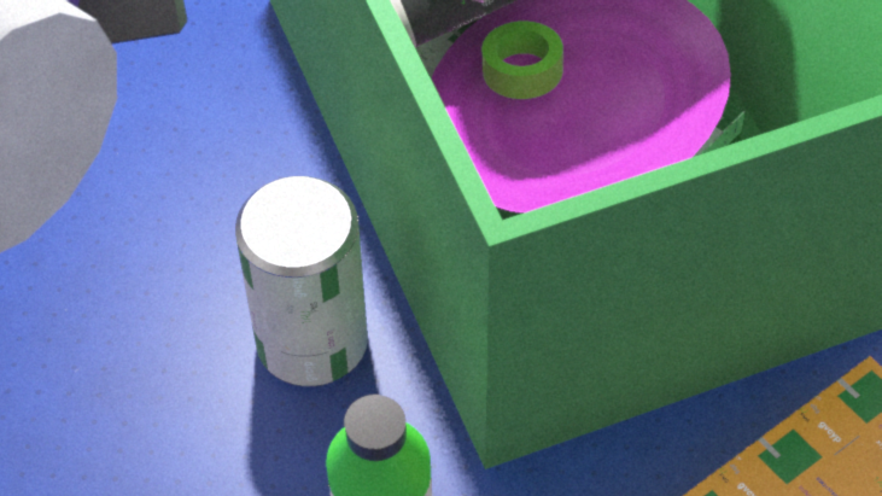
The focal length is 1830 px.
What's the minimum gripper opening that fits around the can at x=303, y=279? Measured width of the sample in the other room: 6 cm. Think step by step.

Distance from the camera ≈ 98.9 cm
Endpoints: (246, 286), (362, 276)
Size in pixels = sqrt((362 - 246)^2 + (286 - 276)^2) = 116 px
Real size = distance from the camera * size in pixels / focal length = 98.9 * 116 / 1830 = 6.3 cm
